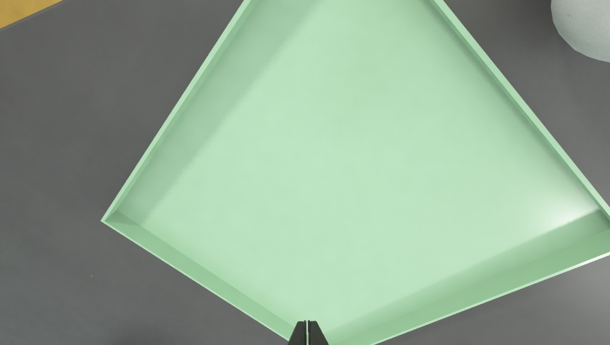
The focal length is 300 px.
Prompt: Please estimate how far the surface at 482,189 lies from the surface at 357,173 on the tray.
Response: 3 inches

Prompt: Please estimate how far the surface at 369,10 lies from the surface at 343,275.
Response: 7.5 inches

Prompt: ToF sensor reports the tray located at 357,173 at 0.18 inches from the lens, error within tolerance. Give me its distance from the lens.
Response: 0.18 inches can't be right. It looks like about 7.5 inches.

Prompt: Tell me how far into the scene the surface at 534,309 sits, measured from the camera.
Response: 9.2 inches

